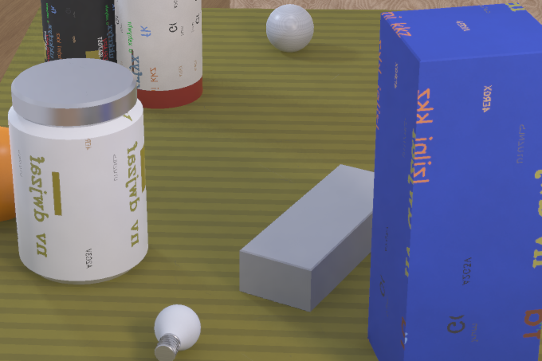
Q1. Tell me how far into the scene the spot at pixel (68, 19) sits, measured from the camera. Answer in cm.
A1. 111 cm.

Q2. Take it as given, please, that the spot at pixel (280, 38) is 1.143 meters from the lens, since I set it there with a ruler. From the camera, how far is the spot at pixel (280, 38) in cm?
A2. 114.3 cm.

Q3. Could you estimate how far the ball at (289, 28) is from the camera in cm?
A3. 113.9 cm.

